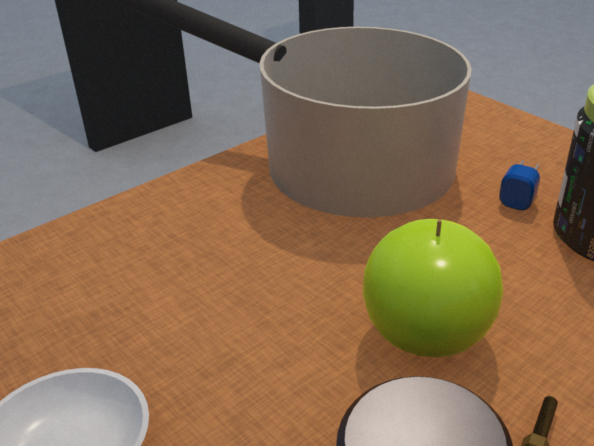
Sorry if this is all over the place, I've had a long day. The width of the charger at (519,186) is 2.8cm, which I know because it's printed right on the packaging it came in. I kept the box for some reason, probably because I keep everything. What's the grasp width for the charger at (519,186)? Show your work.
True size ≈ 2.8 cm (given)
So the width is 2.8 cm.
